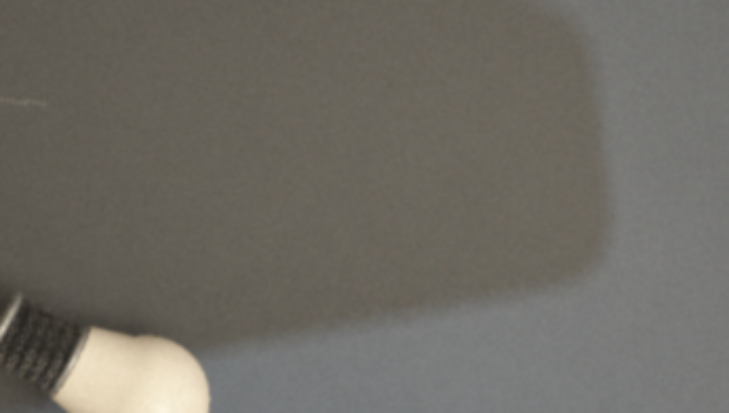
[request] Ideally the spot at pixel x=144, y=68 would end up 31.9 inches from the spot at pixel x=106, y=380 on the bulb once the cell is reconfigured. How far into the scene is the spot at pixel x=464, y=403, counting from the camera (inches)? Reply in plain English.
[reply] Seen from the camera, the spot at pixel x=464, y=403 lies at a depth of 8.1 inches.
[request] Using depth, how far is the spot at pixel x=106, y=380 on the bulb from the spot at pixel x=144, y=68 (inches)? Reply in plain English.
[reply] The direct distance between the spot at pixel x=106, y=380 on the bulb and the spot at pixel x=144, y=68 works out to 1.9 inches.
